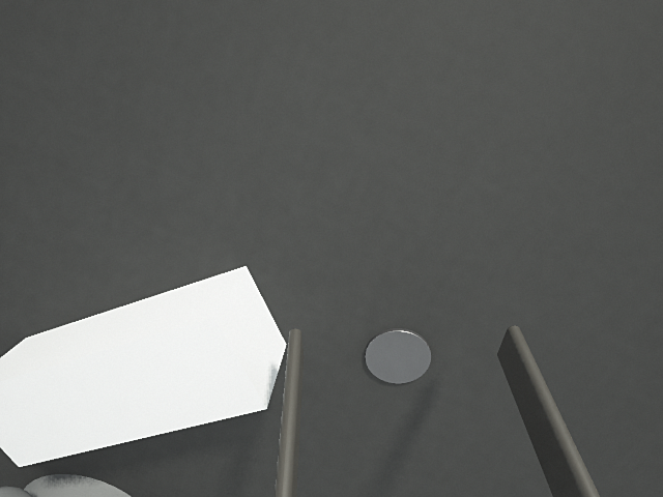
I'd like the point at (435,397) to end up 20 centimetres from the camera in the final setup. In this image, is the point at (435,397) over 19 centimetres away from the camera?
No
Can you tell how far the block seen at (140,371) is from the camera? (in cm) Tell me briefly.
Approximately 12.8 centimetres.
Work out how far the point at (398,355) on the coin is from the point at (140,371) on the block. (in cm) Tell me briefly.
Roughly 9 centimetres.
